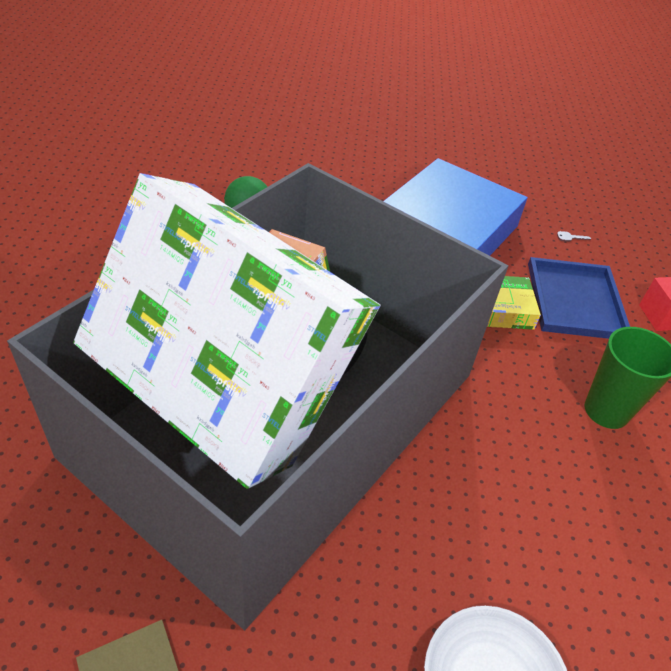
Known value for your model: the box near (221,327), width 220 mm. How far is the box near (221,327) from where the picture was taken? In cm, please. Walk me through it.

Physical size ~ 22.0 cm, as given
Endpoints: (105, 261), (326, 404)
Apparent size = sqrt((326 - 105)**2 + (404 - 261)**2) = 263 px
Focal length ~ 650 px
Depth = focal length * physical size / apparent size = 650 * 22.0 / 263 = 54.4 cm
